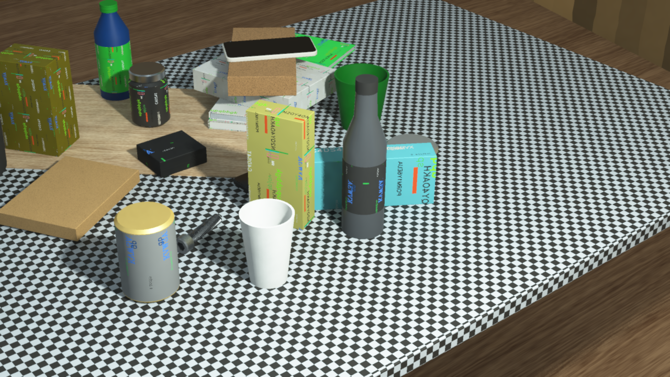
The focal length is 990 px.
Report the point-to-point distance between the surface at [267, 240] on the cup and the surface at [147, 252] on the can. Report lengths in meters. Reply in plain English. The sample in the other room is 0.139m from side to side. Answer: I'd say 0.15 m.
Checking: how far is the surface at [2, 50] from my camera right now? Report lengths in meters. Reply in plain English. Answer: It's about 3.81 m away.
